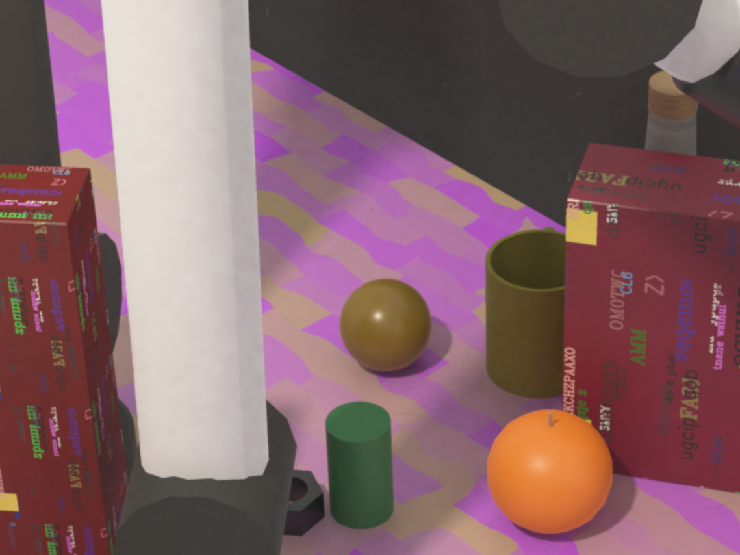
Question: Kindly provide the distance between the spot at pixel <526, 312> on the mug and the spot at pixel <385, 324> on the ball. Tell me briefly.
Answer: About 3.7 inches apart.

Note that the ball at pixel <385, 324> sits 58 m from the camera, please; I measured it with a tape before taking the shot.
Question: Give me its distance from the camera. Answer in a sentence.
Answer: About 58.2 inches, going by the photo. Is 58 m a typo?

